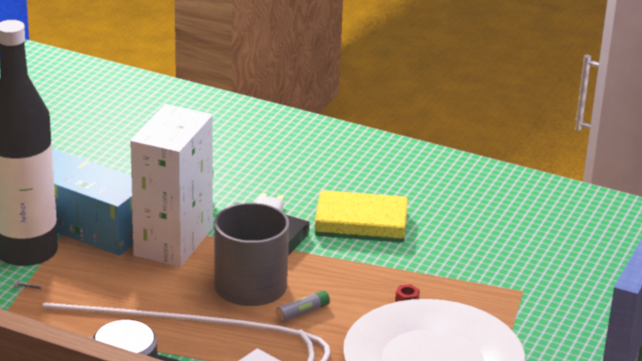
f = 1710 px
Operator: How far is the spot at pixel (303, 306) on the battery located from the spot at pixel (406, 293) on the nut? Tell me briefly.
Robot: approx 0.13 meters
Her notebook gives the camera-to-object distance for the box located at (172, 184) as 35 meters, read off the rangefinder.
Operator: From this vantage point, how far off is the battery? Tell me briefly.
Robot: Looks like 1.98 meters.
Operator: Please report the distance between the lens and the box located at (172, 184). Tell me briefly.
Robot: It looks closer to 2.01 meters, so I'd double-check that 35 meters.
